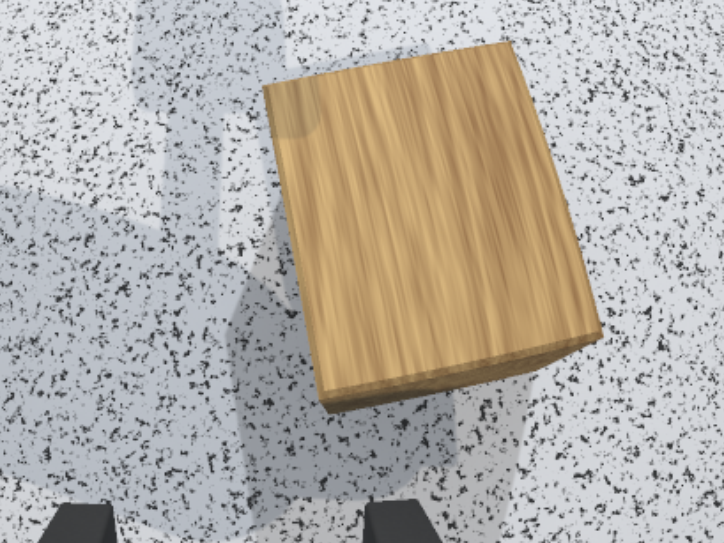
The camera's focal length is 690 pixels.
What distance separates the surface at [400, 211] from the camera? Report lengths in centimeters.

12 cm

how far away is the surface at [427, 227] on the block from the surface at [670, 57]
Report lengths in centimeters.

11.8 cm

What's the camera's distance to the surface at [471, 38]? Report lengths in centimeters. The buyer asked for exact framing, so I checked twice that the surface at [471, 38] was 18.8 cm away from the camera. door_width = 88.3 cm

18.8 cm

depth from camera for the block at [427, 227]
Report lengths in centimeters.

12 cm

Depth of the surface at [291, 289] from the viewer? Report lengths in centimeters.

16.9 cm

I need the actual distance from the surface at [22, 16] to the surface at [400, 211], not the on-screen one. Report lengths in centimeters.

15.1 cm

